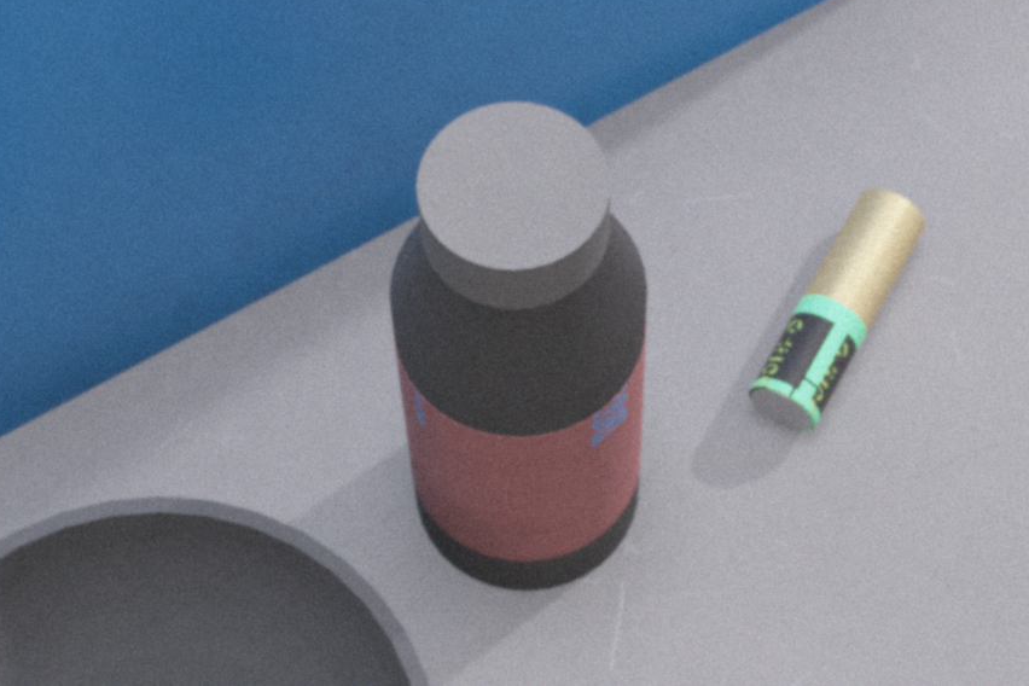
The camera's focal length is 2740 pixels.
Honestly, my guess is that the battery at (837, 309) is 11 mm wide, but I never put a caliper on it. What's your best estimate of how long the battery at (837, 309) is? 52 mm
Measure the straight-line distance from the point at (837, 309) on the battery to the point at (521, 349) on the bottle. 108 mm
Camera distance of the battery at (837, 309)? 526 mm
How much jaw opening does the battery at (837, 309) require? 14 mm
